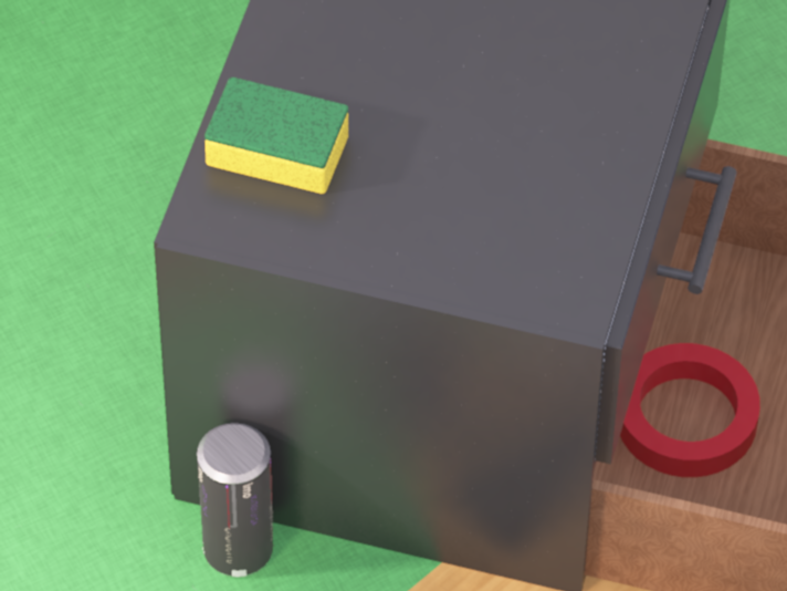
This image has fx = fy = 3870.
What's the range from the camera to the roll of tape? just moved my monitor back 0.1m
3m.
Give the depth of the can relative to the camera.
2.8m.
